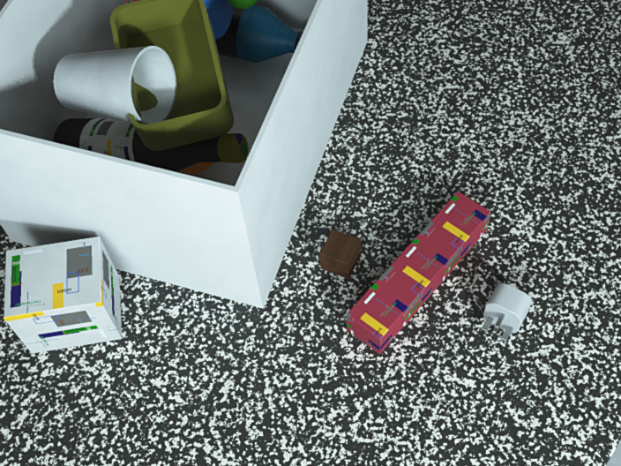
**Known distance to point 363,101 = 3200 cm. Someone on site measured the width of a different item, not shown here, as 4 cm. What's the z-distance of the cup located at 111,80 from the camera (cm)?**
Depth: 83.8 cm.

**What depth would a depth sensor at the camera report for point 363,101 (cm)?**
I think there's been a mix-up: it looks like 106.9 cm, not 3200 cm.

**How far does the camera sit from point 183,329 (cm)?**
Close to 91.8 cm.

